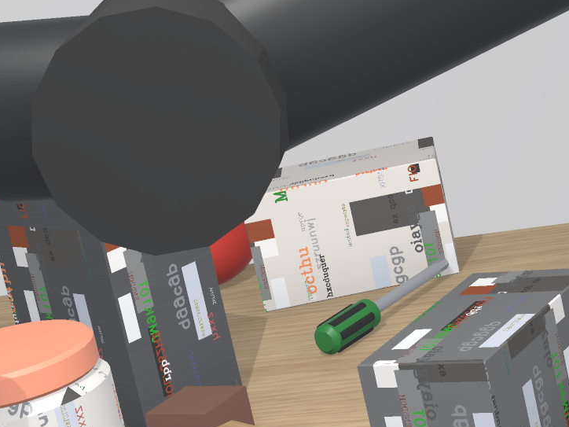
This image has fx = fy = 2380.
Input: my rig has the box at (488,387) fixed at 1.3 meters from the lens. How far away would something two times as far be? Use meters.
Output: That comes to 2.6 meters.
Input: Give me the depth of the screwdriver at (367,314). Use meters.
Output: The camera is 1.67 meters from the screwdriver at (367,314).
